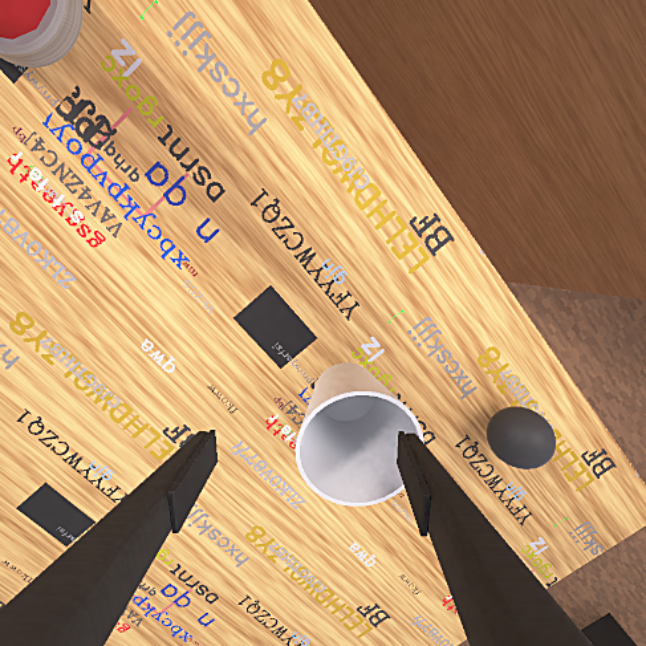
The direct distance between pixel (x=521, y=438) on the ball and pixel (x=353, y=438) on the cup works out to 15 cm.
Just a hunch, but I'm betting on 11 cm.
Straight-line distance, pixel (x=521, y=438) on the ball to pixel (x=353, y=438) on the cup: 15 cm.
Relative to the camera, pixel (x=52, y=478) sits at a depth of 33 cm.
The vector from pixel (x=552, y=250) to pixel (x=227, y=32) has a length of 81 cm.
